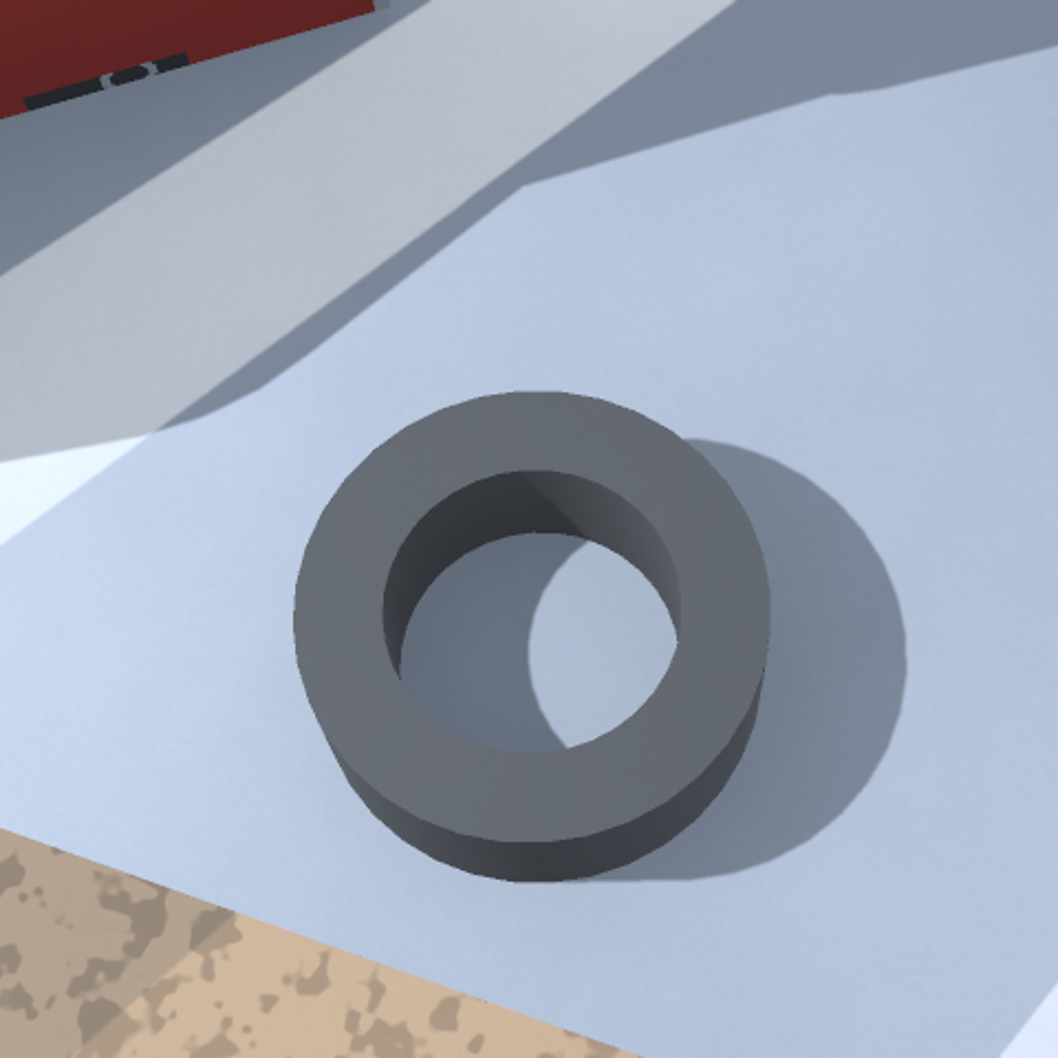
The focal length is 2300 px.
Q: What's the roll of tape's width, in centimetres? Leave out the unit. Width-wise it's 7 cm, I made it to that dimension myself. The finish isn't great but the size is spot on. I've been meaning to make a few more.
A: 7
